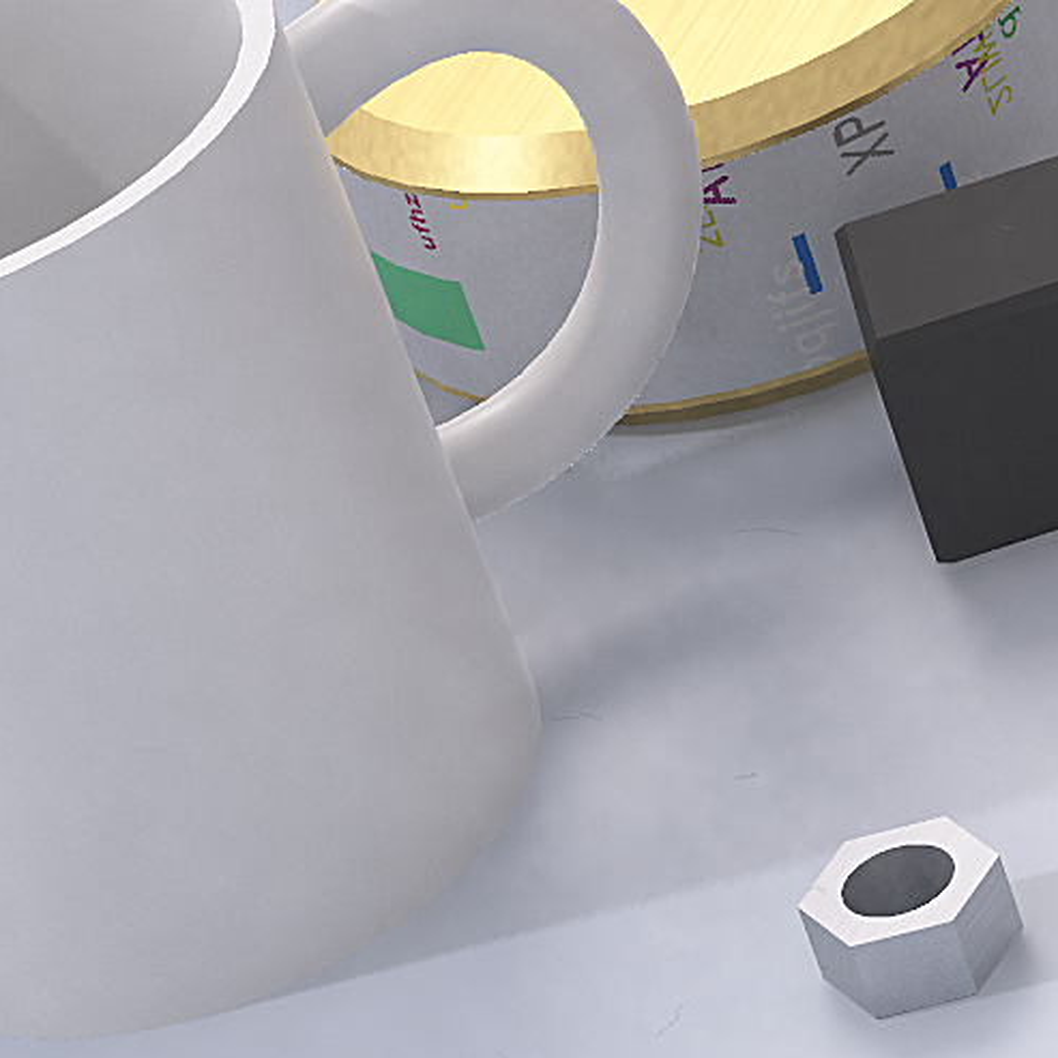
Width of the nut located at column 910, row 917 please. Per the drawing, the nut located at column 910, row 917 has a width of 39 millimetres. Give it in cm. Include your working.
Physical size ≈ 3.9 cm, as given
Answer: 3.9 cm
